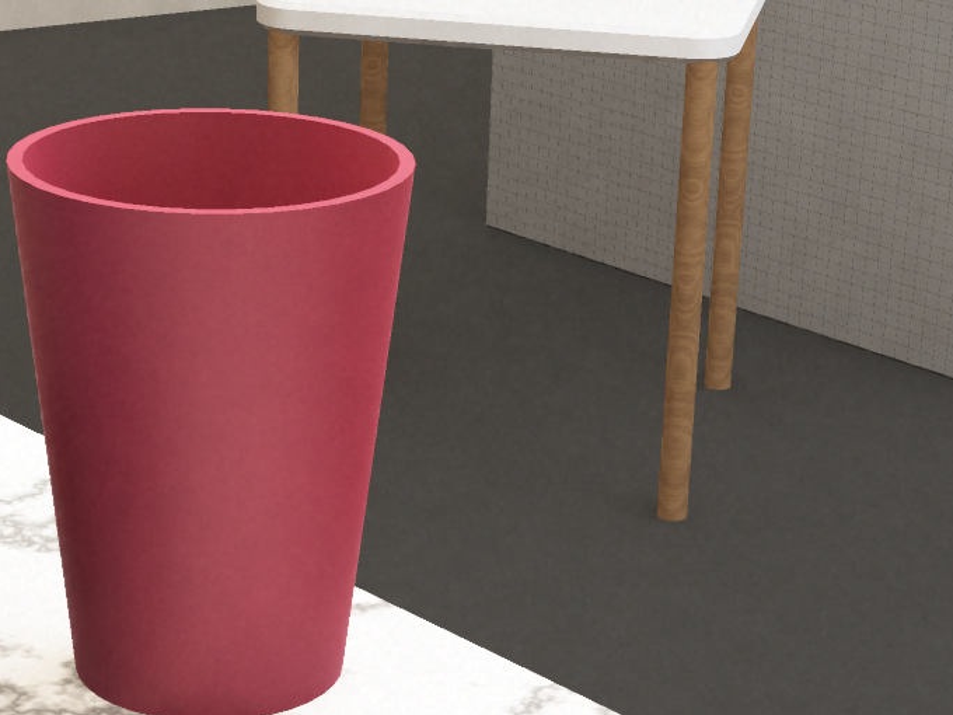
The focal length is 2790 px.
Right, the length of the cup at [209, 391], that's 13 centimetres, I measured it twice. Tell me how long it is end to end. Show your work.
Physical span = 13.0 cm (given)
Answer: 13.0 cm
